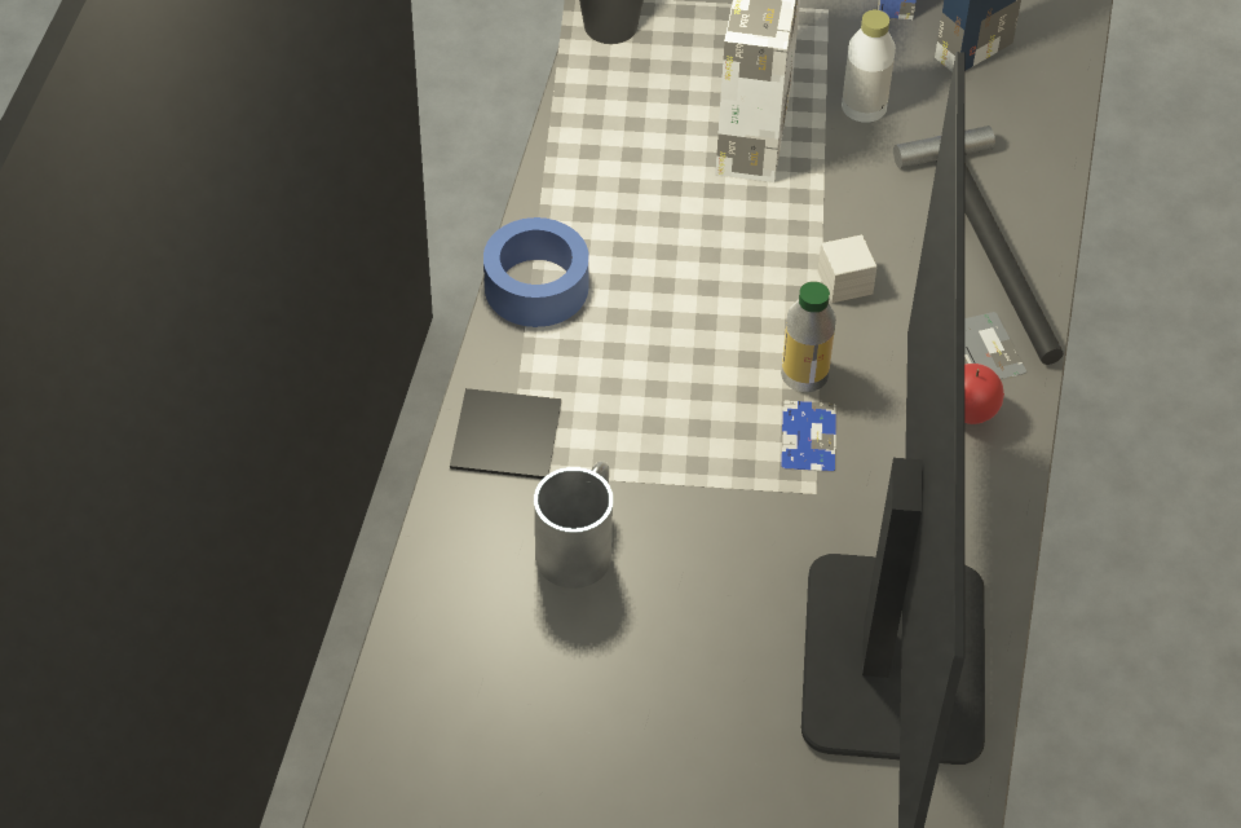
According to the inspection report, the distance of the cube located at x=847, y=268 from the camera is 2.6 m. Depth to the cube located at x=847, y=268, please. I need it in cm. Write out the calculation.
Distance ≈ 260.0 cm (as stated)
There's nothing to calculate: the depth is 260.0 cm.
